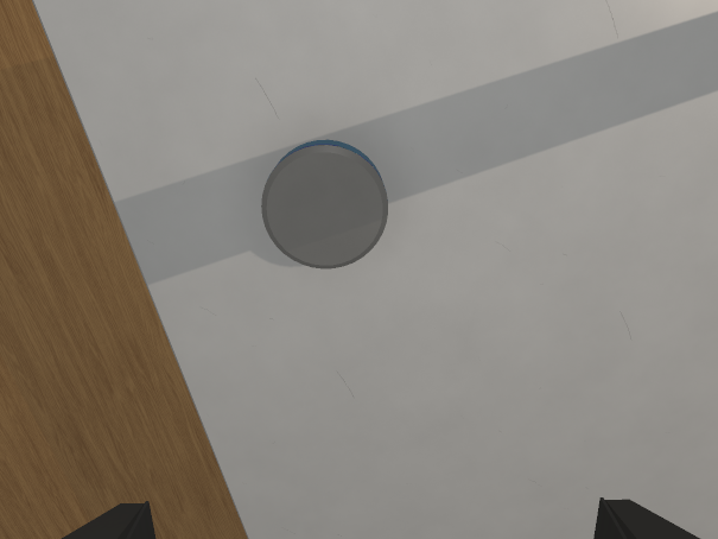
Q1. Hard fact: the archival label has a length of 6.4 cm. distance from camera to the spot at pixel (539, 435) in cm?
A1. 46.7 cm

